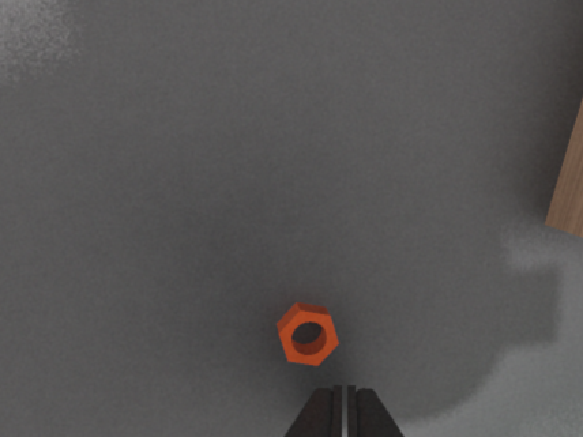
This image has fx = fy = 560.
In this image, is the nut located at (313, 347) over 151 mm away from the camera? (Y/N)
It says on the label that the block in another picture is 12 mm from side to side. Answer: N.
